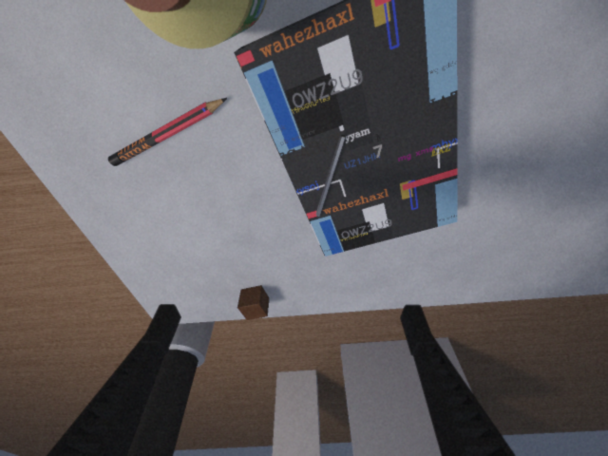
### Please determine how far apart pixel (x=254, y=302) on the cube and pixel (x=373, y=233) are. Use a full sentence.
A straight line from pixel (x=254, y=302) on the cube to pixel (x=373, y=233) would be 18.3 centimeters long.

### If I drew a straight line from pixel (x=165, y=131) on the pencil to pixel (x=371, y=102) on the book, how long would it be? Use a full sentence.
Measured point to point, pixel (x=165, y=131) on the pencil and pixel (x=371, y=102) on the book are 17.1 centimeters apart.

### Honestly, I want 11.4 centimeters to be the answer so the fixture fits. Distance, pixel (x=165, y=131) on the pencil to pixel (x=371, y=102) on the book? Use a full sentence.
The 3D distance between pixel (x=165, y=131) on the pencil and pixel (x=371, y=102) on the book comes to 17.1 centimeters.

